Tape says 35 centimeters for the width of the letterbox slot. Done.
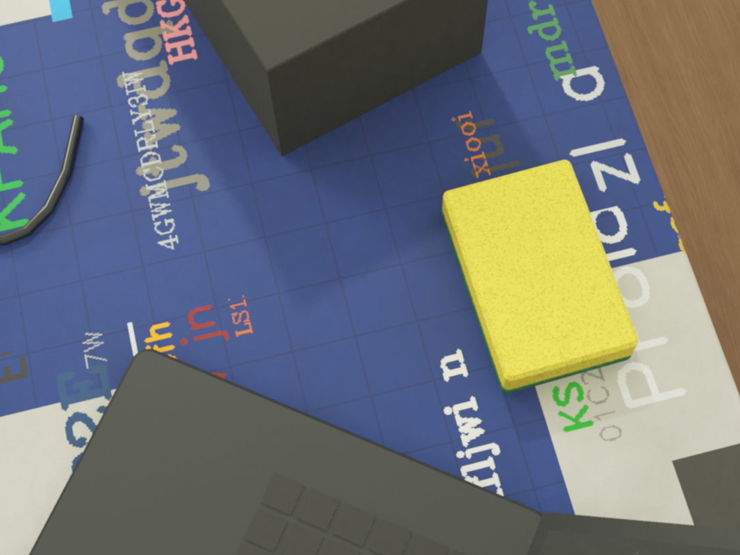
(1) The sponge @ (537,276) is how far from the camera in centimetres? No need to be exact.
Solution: 65
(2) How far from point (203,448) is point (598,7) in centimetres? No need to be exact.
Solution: 114
